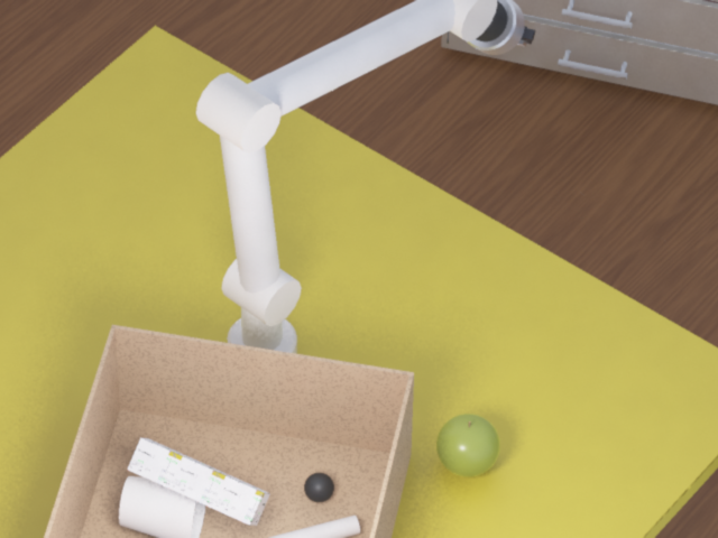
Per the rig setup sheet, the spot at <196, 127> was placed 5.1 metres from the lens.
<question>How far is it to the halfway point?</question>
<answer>2.55 metres</answer>
